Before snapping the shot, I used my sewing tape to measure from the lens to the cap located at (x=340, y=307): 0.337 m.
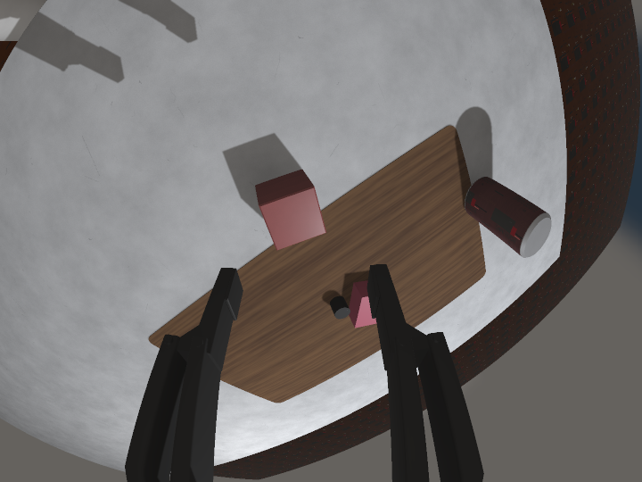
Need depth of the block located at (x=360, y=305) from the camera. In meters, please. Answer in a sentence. The range from the camera to the block located at (x=360, y=305) is 0.333 m.
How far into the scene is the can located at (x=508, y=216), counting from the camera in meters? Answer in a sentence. The camera sees the can located at (x=508, y=216) at a depth of 0.258 m.
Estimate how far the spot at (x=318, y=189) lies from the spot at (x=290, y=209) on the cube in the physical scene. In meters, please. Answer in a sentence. The straight-line distance between the spot at (x=290, y=209) on the cube and the spot at (x=318, y=189) is 0.059 m.
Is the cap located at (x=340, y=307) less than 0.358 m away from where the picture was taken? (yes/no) yes
